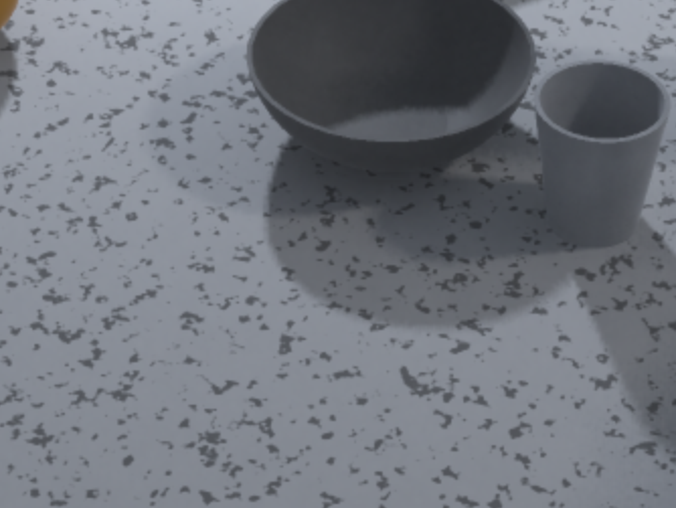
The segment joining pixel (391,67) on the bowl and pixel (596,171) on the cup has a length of 0.199 m.
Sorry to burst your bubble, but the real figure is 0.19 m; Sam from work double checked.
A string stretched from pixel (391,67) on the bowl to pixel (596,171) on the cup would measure 0.19 m.
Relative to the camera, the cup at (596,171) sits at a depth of 1.143 m.
